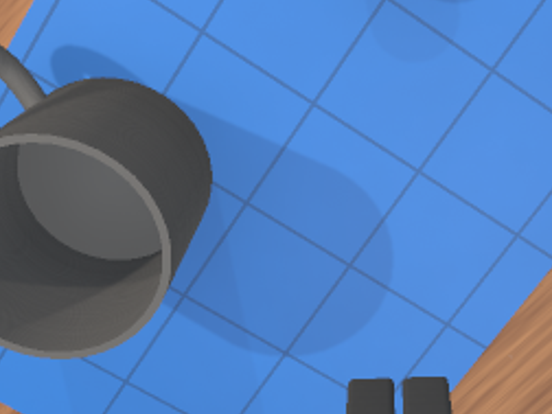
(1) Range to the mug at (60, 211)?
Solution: Relative to the camera, the mug at (60, 211) sits at a depth of 15.7 inches.
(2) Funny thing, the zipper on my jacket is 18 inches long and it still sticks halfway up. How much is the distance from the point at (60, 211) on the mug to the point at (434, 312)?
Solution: The 3D distance between the point at (60, 211) on the mug and the point at (434, 312) comes to 6.8 inches.
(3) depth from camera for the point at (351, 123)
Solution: The camera depth at the point at (351, 123) is 14.7 inches.
